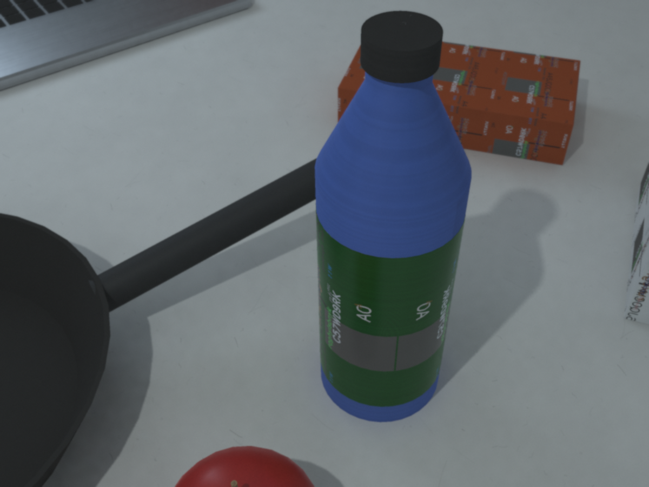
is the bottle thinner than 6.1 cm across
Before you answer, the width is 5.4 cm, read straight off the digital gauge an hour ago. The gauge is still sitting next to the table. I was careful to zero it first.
yes

